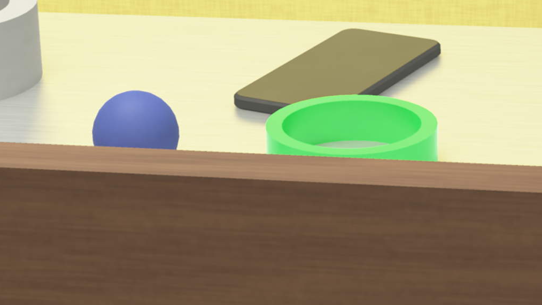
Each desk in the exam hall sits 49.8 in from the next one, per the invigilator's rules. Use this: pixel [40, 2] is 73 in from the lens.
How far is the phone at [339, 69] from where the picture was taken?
That's 55.1 in.
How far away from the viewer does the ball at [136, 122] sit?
48.3 in.
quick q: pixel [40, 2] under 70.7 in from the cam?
No
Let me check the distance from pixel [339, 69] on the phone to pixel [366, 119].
It comes to 4.3 in.
